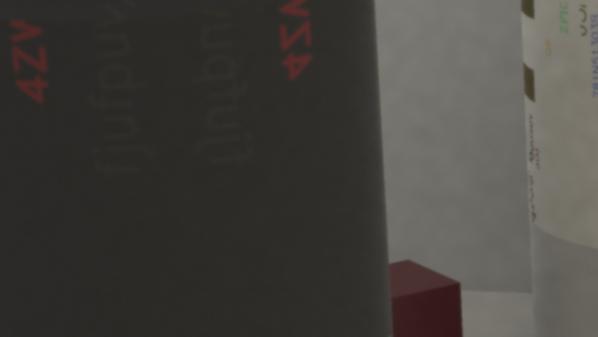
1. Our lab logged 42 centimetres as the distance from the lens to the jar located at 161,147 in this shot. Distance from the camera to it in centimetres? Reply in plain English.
Using the given value, 42 centimetres.
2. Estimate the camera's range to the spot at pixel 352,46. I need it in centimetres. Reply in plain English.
44.4 centimetres from the camera.
